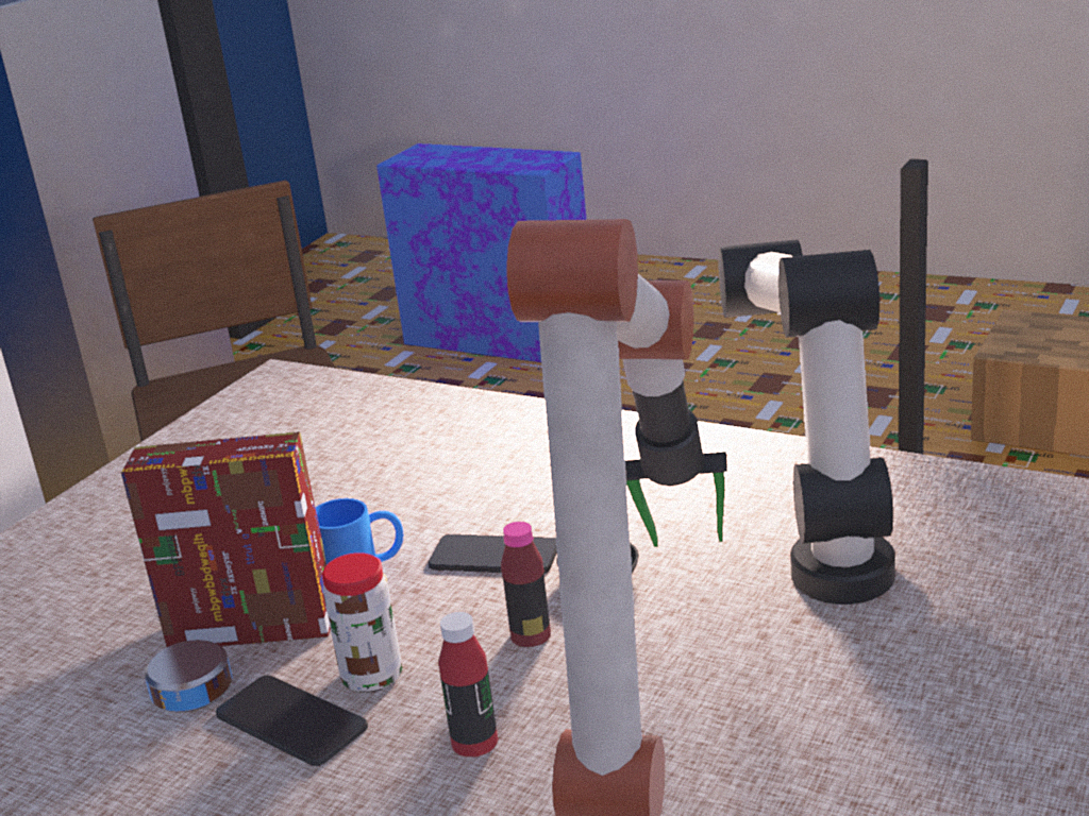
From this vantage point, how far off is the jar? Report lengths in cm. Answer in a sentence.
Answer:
The camera is 141cm from the jar.
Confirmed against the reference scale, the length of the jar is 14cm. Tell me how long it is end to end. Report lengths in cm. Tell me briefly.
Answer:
14cm, as you mentioned.
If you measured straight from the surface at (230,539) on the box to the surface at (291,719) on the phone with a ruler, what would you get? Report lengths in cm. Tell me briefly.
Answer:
Straight line: 20cm.
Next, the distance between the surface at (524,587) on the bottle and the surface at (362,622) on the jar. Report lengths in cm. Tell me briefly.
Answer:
17cm
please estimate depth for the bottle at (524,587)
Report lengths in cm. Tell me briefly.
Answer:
Depth: 145cm.
